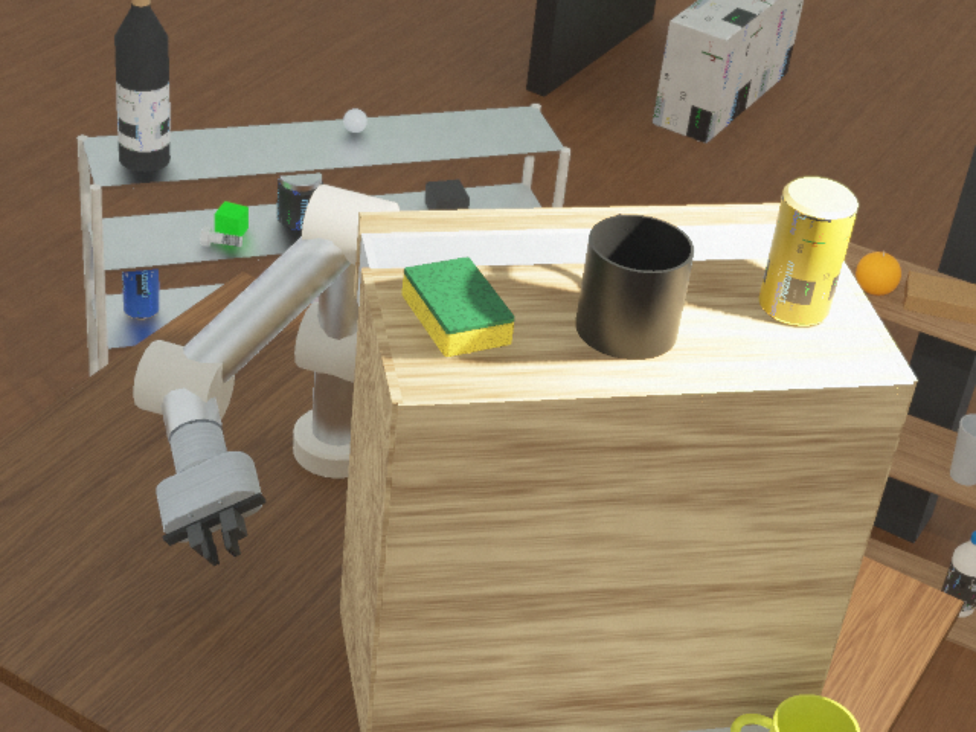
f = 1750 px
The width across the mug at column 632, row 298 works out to 0.3 feet.
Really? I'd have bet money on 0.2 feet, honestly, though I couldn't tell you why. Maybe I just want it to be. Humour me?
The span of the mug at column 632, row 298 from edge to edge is 0.3 feet.
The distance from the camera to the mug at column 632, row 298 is 4.9 feet.
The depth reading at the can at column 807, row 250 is 5 feet.
